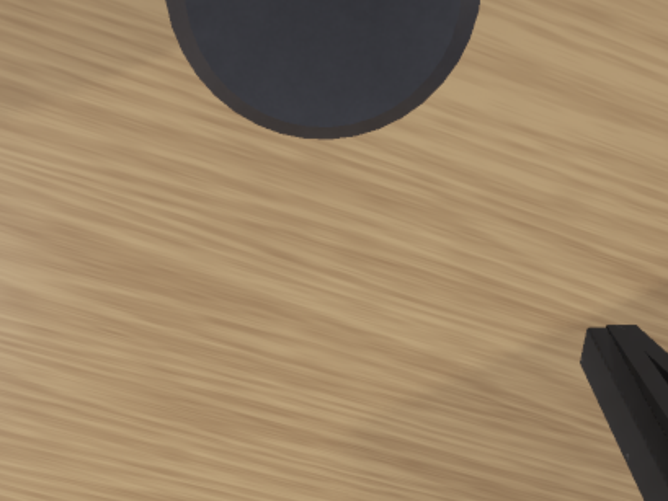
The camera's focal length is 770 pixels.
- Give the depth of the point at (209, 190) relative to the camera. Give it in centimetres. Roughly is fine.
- Measured from the camera, the point at (209, 190) is 29 cm away.
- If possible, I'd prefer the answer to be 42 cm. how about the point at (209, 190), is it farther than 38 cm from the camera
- no
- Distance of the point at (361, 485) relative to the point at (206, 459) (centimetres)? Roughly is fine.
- In the real scene, the point at (206, 459) and the point at (361, 485) are separated by 8 cm, point to point.
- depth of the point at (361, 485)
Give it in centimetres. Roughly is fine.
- The distance between the lens and the point at (361, 485) is 37 cm.
